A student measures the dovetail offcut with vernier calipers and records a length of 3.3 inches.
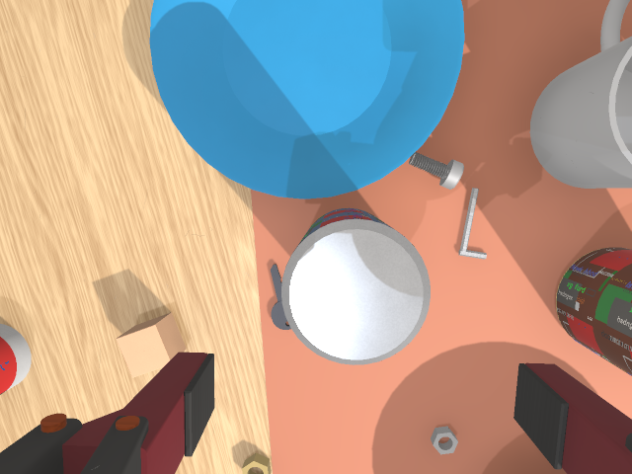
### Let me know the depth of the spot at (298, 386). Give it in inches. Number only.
12.5

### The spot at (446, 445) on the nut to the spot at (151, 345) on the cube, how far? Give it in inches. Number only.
8.8

